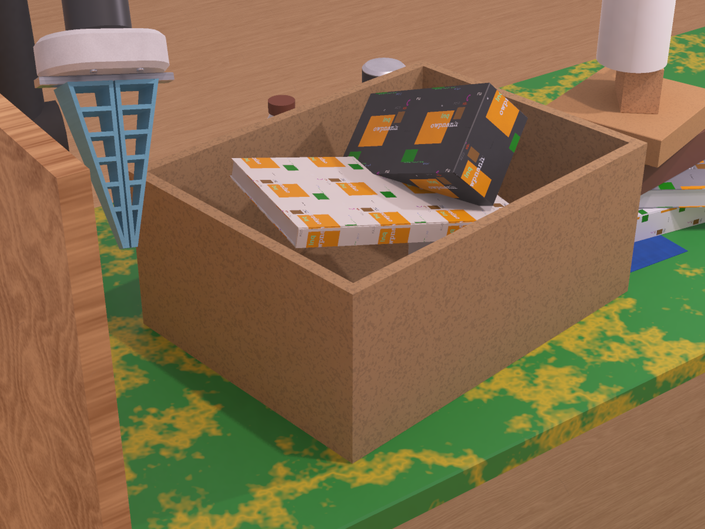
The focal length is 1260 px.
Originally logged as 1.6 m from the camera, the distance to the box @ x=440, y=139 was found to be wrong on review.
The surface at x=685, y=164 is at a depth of 1.421 m.
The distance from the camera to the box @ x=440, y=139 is 1.173 m.
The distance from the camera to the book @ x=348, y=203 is 1.141 m.
